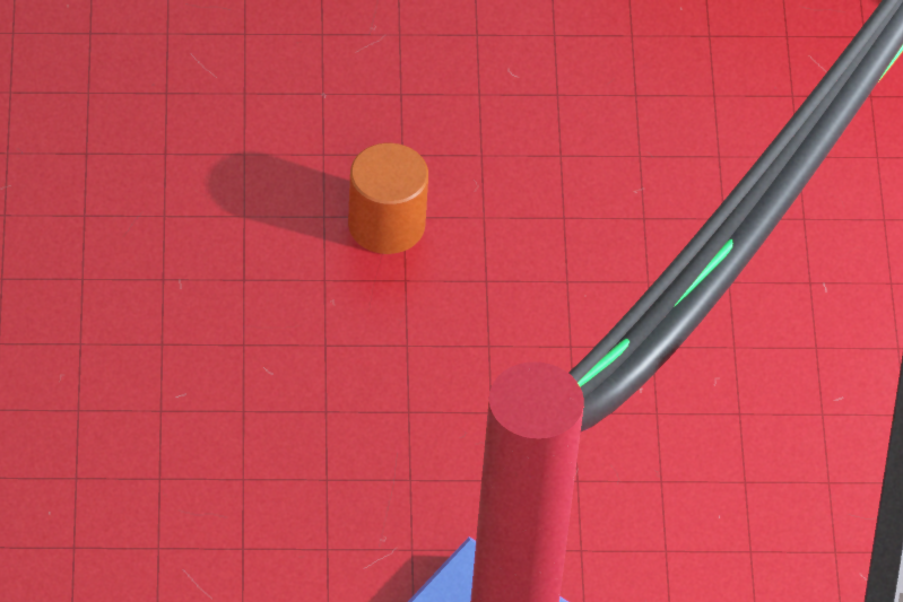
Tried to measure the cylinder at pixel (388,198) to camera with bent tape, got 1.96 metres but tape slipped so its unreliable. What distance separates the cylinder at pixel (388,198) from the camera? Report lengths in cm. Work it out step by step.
Actual size ≈ 4.1 cm
Edge pixels: (386, 253), (390, 144)
Size in pixels = √((390 − 386)² + (253 − 144)²) = 109 px
Focal length ≈ 4180 px
Depth = focal length × actual size ÷ size in pixels = 4180 × 4.1 ÷ 109 = 157.2 cm
